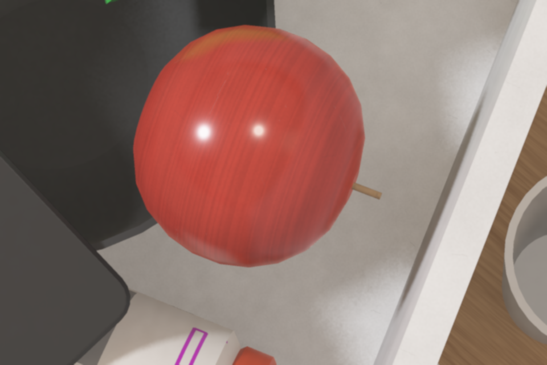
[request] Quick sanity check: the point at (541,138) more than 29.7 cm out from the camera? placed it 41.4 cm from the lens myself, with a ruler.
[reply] yes
